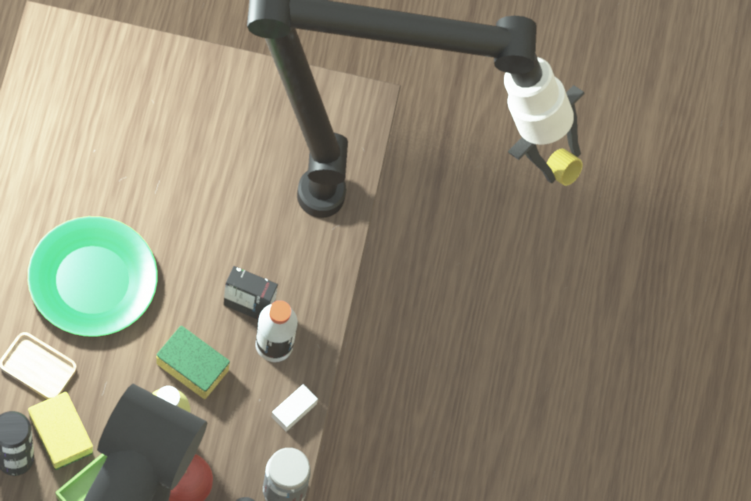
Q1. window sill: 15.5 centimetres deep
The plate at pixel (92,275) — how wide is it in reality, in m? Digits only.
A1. 0.18

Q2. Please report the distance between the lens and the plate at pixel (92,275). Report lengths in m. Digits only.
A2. 3.56

